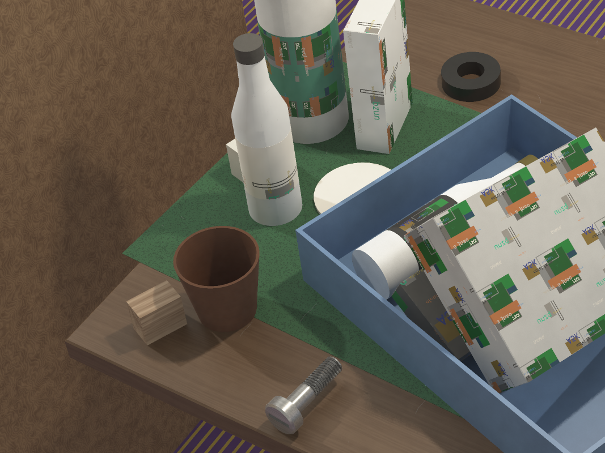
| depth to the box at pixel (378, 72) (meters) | 1.72 |
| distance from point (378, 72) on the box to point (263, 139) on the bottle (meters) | 0.16 |
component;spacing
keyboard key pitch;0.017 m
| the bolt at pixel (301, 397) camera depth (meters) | 1.53 |
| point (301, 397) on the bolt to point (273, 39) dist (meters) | 0.42 |
